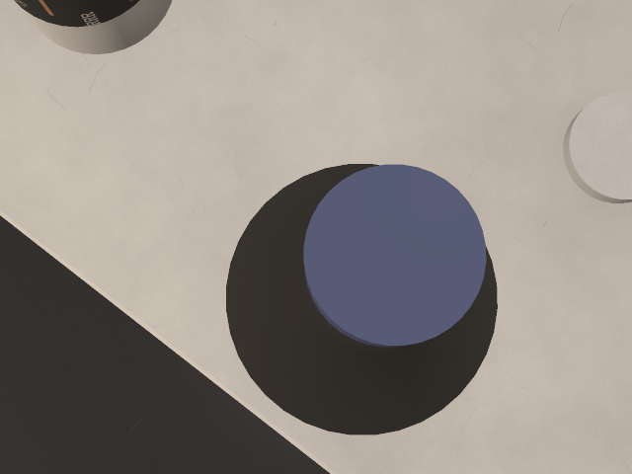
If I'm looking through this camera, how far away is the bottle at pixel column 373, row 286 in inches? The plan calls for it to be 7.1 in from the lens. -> Approximately 6.4 in.
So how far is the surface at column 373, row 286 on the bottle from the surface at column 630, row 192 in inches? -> Approximately 12.8 in.
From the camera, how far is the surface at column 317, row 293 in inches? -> Approximately 6.4 in.
